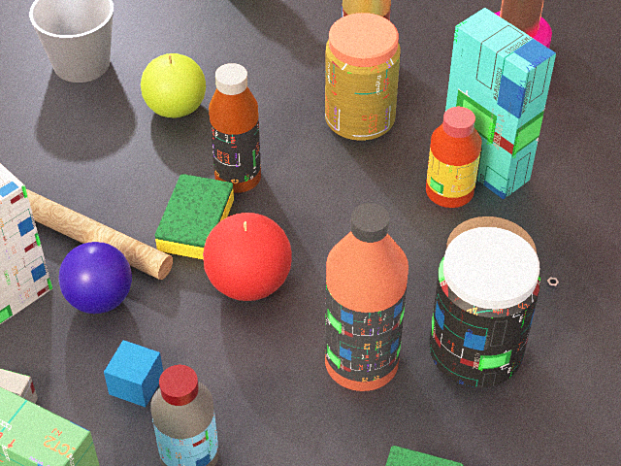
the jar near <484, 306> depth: 0.97m
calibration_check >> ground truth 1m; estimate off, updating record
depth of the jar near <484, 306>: 1m
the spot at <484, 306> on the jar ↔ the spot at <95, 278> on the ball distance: 0.36m
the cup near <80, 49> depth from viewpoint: 1.312m
